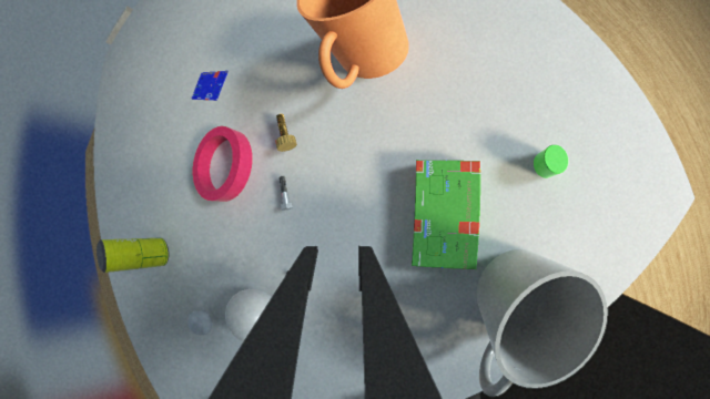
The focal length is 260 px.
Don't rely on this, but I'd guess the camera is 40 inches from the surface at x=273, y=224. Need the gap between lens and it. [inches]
About 11.8 inches

